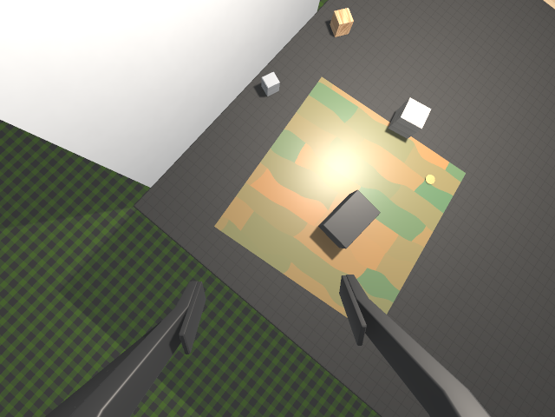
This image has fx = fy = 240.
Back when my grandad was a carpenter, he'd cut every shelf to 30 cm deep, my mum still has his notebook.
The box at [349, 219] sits 40 cm from the camera.
